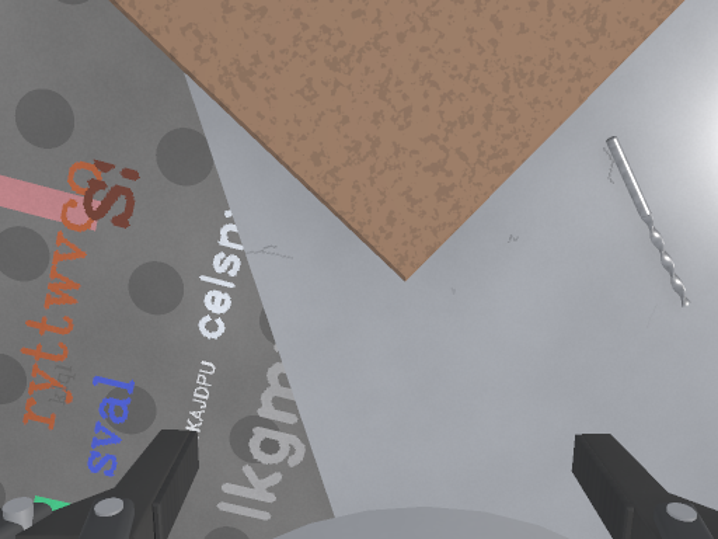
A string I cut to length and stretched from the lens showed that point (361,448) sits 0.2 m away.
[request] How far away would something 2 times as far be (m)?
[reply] 0.4 m
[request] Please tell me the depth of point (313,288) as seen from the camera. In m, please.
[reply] roughly 0.189 m
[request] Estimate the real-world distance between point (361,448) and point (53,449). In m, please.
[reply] roughly 0.095 m
